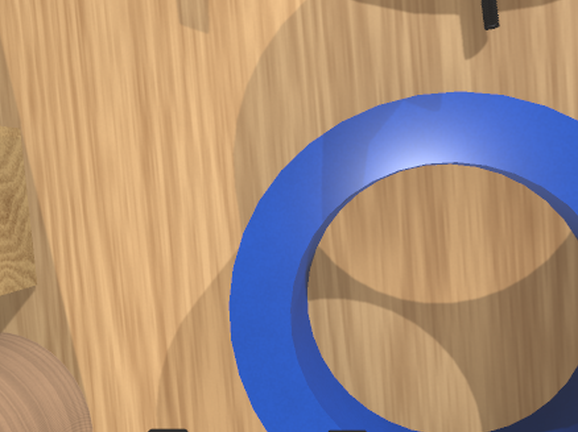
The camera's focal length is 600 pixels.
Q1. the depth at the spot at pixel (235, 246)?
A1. 7 inches

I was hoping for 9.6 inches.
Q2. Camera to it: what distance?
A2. 7 inches

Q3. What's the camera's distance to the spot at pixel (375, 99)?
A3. 6.6 inches

